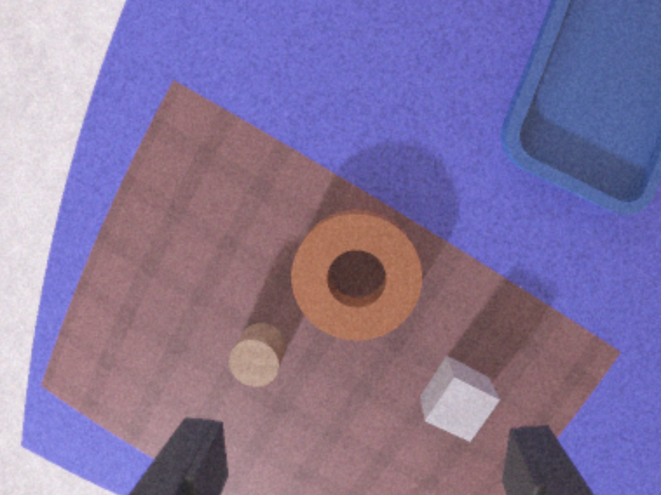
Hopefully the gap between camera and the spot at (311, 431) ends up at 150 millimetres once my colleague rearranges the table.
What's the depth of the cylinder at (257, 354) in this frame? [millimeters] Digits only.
293
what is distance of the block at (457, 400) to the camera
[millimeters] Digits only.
287
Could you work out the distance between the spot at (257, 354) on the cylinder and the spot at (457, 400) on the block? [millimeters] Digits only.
114
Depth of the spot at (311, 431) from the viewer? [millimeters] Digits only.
331
